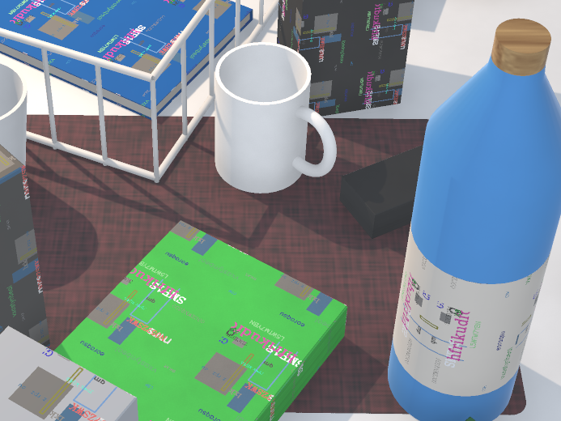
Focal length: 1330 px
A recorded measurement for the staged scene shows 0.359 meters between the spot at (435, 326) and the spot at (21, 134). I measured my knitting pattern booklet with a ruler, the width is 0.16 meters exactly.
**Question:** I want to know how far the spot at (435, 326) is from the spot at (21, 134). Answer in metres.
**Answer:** 0.359 meters

